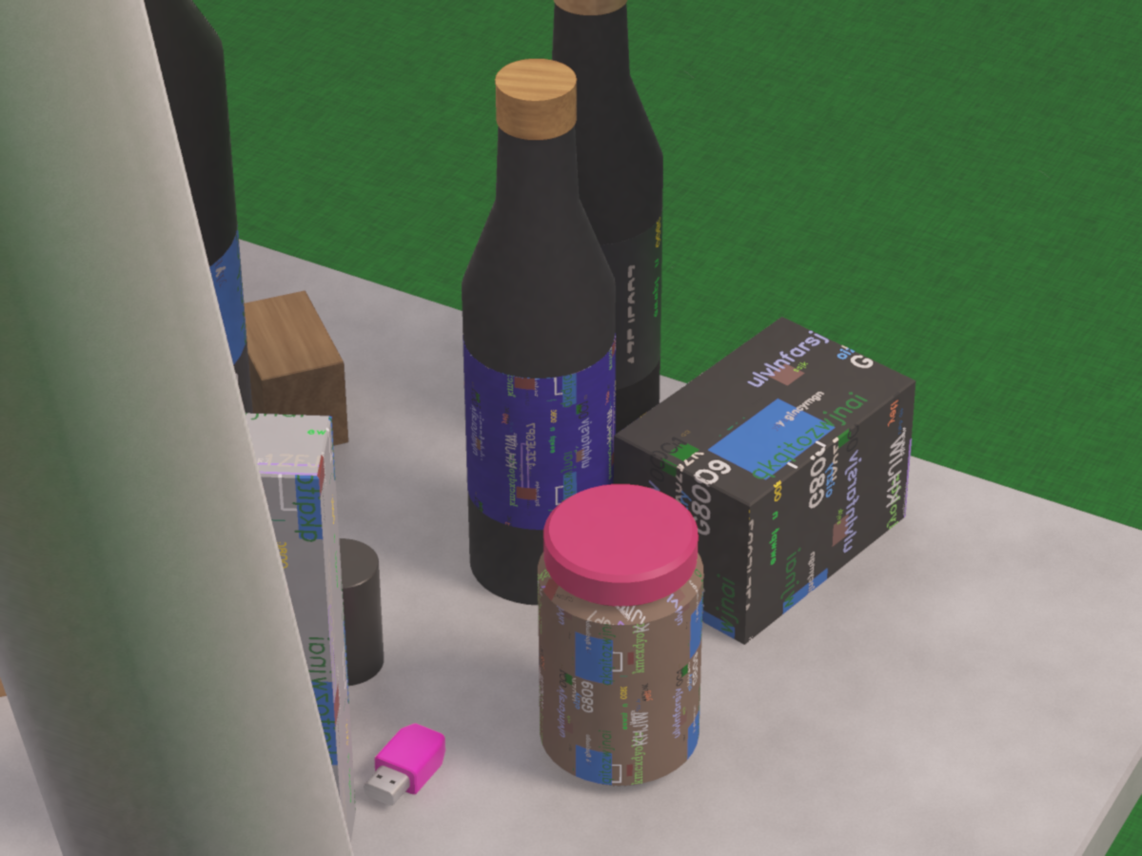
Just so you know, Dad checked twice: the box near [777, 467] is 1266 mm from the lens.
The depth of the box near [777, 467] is 1266 mm.
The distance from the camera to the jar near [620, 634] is 1173 mm.
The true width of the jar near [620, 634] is 60 mm.
